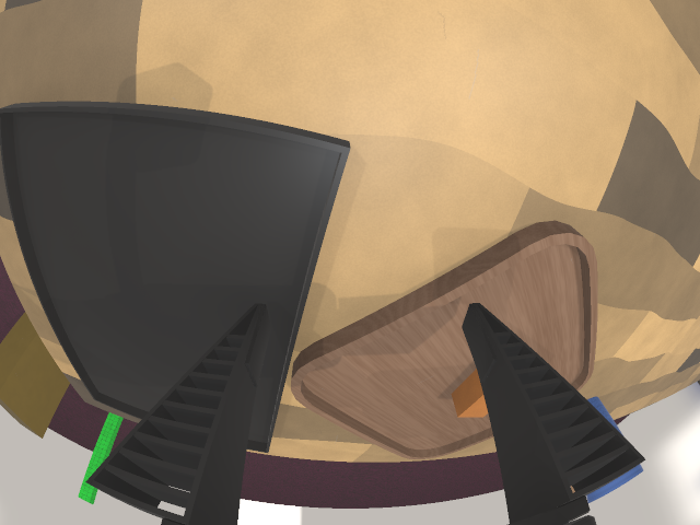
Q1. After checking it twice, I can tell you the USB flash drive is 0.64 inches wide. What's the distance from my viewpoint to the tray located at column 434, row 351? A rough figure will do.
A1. Approx. 6 inches.

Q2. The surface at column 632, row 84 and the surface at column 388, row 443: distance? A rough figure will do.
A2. Approx. 11 inches.

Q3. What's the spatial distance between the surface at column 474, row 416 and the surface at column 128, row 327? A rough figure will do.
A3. Approx. 9 inches.

